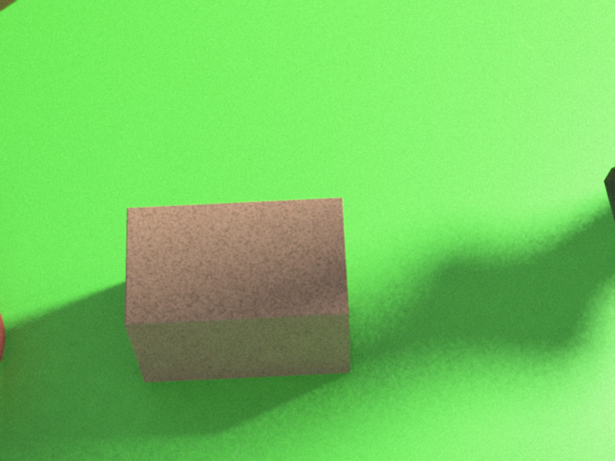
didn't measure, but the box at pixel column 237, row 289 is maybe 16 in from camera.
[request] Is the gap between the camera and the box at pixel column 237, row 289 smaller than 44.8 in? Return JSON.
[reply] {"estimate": true}
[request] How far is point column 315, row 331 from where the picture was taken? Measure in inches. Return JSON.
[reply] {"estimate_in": 32.4}
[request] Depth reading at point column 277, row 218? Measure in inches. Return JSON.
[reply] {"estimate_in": 32.7}
